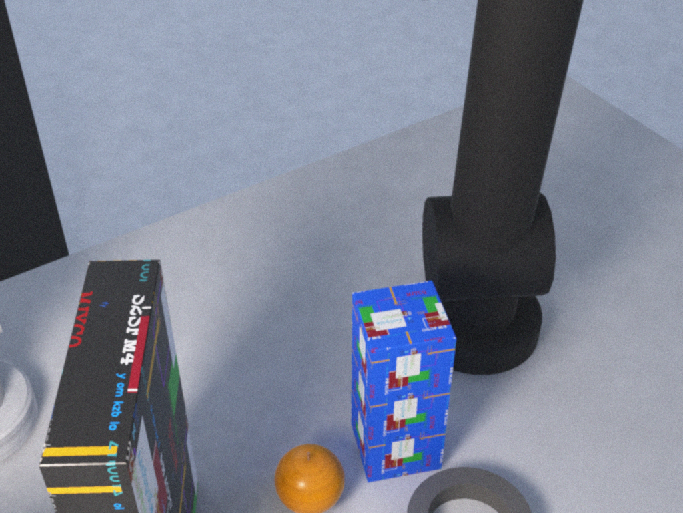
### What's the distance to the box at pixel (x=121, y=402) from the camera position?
61.9 cm

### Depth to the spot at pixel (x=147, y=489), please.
65.2 cm

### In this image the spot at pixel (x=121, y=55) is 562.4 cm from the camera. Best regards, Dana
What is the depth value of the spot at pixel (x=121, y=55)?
562.4 cm

